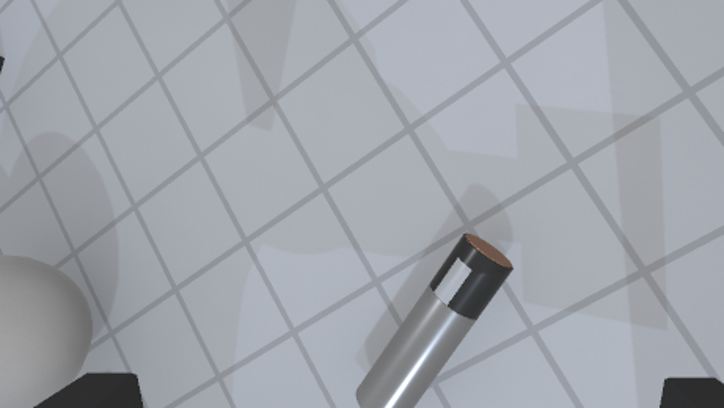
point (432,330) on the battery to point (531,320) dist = 2.6 centimetres
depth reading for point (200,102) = 15.9 centimetres
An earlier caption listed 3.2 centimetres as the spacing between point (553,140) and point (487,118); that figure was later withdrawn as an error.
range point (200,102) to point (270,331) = 7.2 centimetres
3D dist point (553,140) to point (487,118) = 1.7 centimetres
